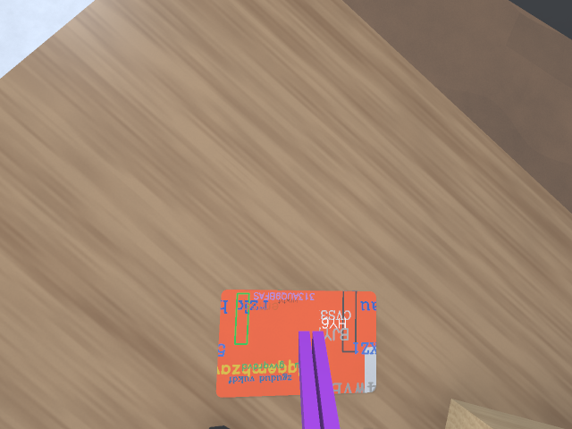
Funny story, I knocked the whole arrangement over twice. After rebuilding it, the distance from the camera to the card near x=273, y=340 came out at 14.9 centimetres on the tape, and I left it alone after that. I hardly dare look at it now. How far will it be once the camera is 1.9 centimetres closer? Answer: 13 centimetres.
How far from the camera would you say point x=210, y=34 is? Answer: 16.1 centimetres.
